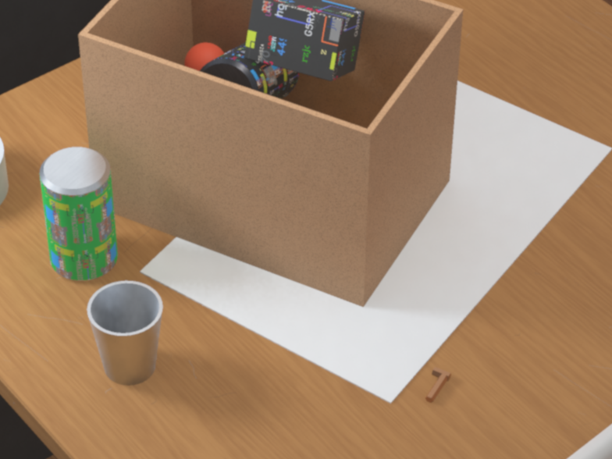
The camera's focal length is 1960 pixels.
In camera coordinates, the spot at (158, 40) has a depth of 1.96 metres.
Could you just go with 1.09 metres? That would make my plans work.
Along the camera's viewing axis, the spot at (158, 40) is 1.96 metres out.
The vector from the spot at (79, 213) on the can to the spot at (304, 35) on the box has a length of 0.27 metres.
